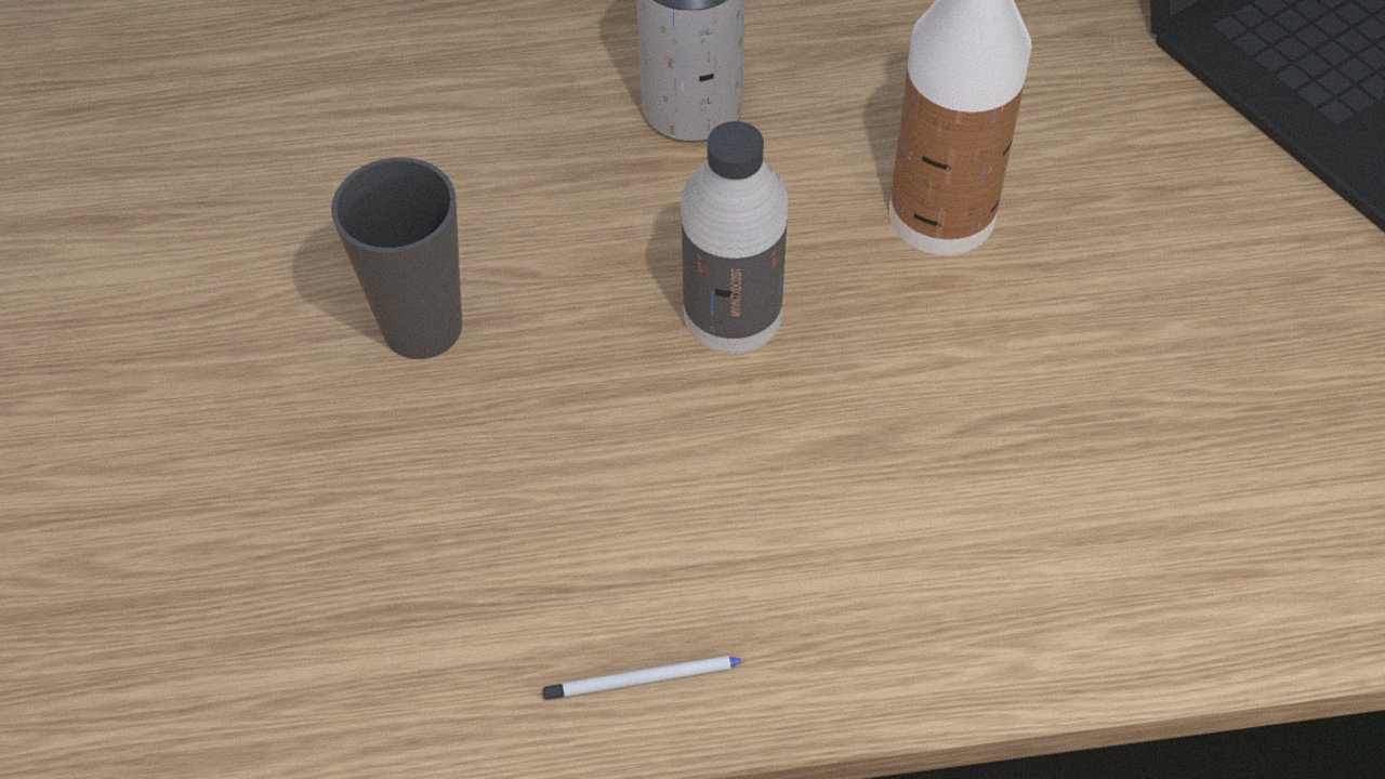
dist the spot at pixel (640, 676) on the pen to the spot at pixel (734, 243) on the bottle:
237 millimetres
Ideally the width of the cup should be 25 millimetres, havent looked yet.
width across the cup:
60 millimetres
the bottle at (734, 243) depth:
932 millimetres
